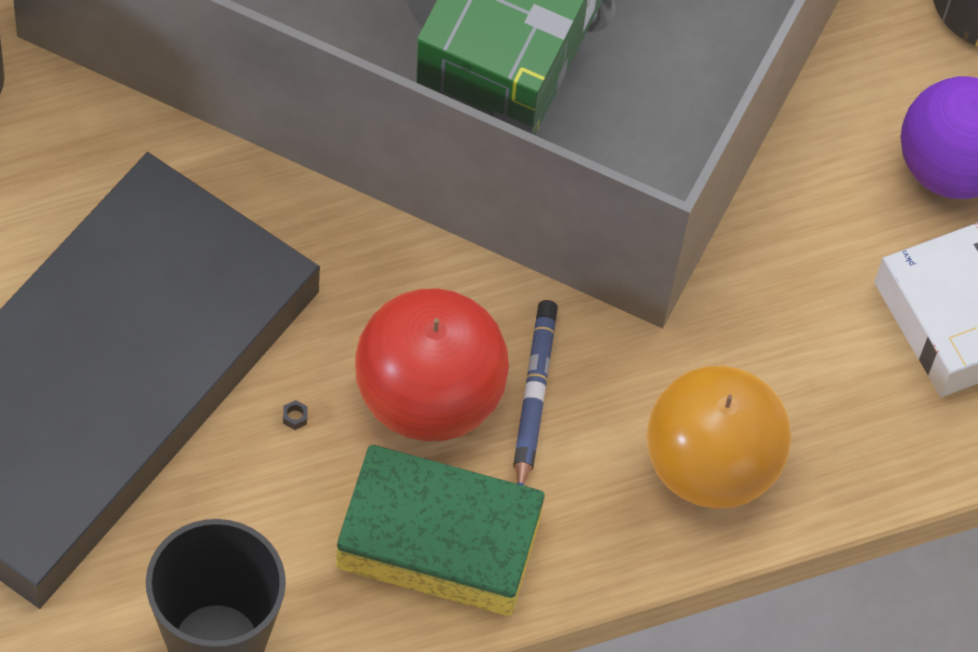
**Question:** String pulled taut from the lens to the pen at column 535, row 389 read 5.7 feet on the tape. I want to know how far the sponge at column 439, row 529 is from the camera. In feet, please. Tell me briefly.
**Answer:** It's 5.5 feet away.

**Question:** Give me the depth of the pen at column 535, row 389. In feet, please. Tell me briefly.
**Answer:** According to the information above, 5.7 feet.

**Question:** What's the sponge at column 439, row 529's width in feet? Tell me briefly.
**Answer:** 0.2 feet wide.

